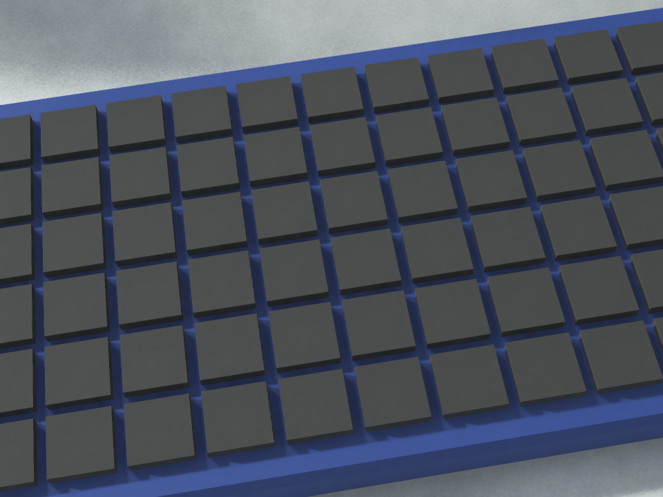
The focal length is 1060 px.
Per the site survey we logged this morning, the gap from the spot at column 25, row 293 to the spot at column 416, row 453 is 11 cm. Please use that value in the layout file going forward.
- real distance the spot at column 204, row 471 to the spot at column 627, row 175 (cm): 13.8
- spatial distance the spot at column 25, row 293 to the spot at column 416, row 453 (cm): 11
